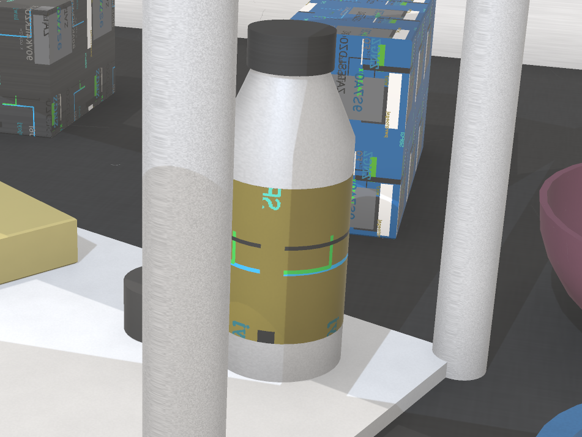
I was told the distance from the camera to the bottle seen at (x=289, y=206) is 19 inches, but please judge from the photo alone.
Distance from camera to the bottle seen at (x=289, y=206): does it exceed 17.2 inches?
no
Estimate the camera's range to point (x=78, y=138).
27.1 inches
